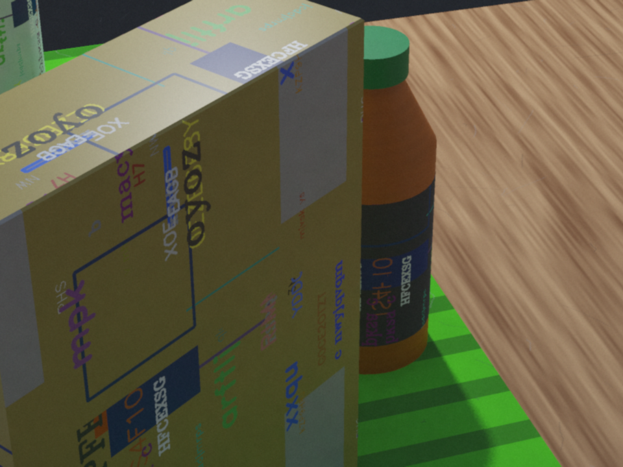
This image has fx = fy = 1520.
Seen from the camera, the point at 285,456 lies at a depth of 55 cm.
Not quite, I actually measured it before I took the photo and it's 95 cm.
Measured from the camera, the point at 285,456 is 95 cm away.
